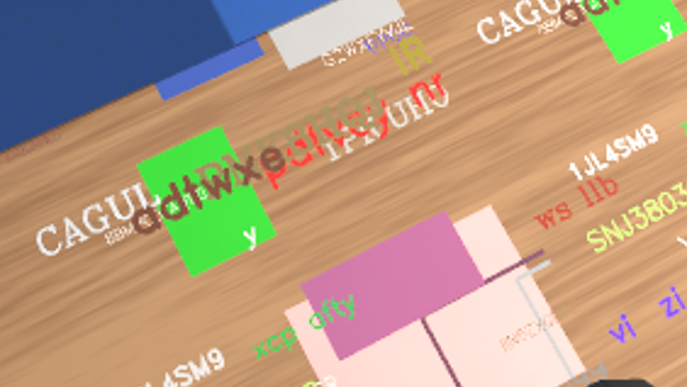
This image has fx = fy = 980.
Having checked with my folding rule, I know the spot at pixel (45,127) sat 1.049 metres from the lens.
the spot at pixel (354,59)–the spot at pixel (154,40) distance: 0.724 metres
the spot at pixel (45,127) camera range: 1.049 metres
